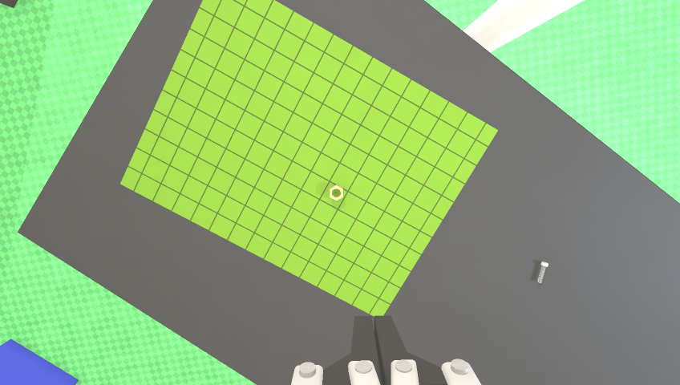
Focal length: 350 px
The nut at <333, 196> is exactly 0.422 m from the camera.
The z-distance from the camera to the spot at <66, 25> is 1.111 m.
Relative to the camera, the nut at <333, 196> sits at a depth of 0.422 m.
